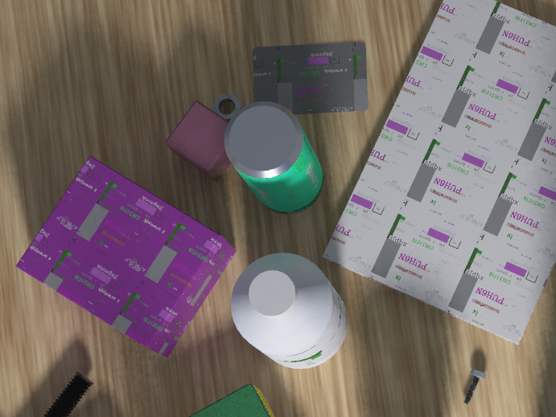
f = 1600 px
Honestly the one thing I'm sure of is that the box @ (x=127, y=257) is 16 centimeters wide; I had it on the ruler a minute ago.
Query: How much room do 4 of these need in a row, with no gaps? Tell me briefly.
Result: It works out to 64 centimeters.
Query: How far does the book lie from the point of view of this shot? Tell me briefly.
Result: The depth is 154.3 centimeters.
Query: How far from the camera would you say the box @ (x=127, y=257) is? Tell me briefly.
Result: It's 145.1 centimeters away.
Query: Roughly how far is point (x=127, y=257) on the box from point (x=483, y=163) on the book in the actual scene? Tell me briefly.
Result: 34.8 centimeters
